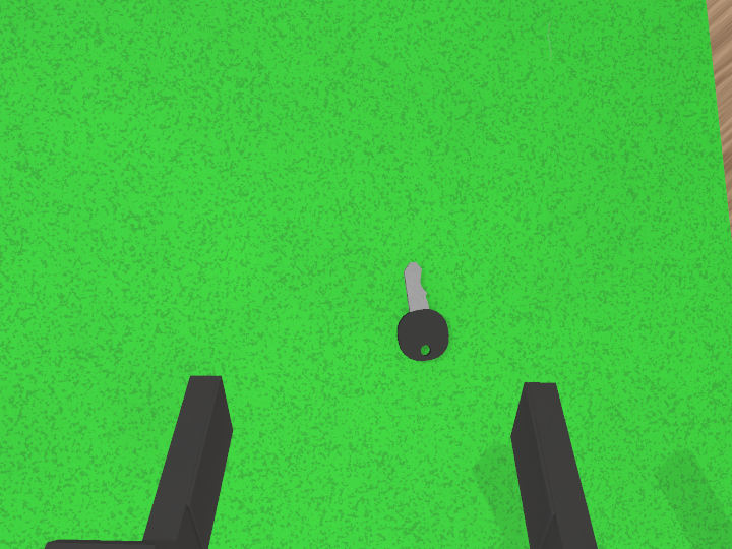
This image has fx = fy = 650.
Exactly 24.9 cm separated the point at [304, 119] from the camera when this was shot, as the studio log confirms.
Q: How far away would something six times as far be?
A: Going by the figure you gave, it's 149.4 cm.
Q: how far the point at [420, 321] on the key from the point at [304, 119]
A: Straight line: 8.9 cm.
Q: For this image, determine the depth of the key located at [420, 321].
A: The depth is 24.9 cm.
